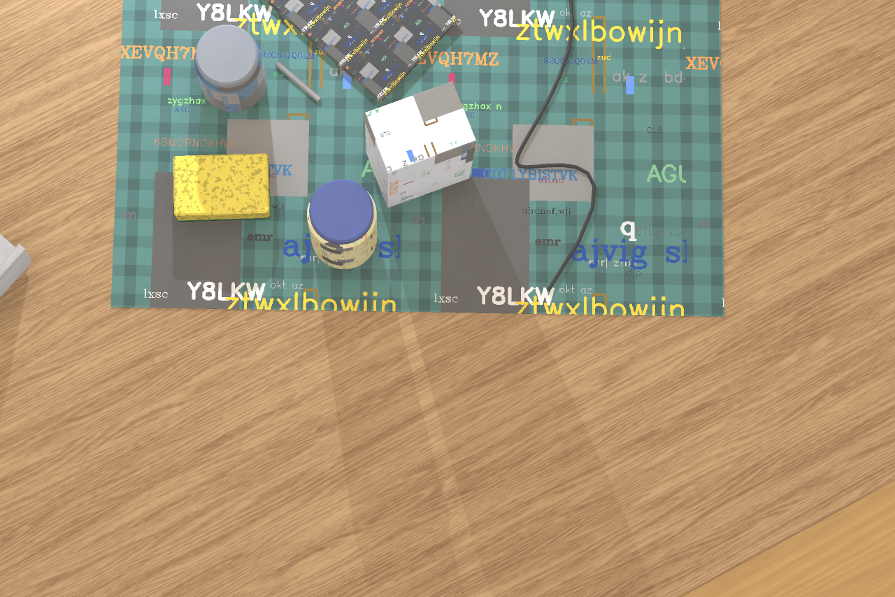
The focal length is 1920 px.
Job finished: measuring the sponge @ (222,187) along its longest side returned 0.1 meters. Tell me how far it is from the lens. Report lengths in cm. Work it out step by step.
Actual size = 10.0 cm (from the question)
Opposite edges: (173, 189), (269, 186)
Size in pixels = sqrt((269 - 173)^2 + (189 - 186)^2) = 96 px
Depth = focal length * actual size / size in pixels = 1920 * 10.0 / 96 = 200.0 cm
